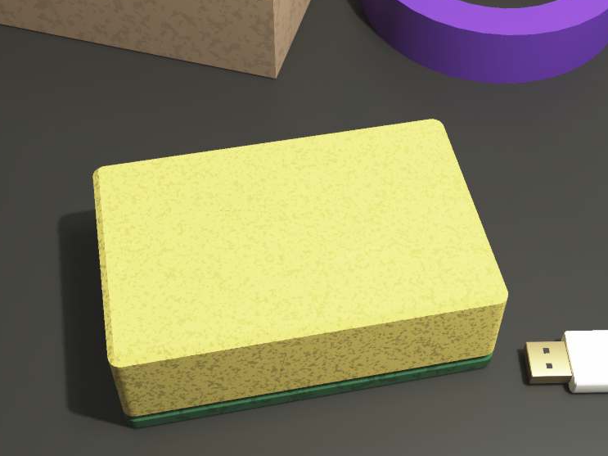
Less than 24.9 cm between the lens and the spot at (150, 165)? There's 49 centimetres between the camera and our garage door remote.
No
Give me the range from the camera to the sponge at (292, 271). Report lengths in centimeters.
28.5 cm
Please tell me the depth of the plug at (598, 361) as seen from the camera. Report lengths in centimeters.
30.1 cm
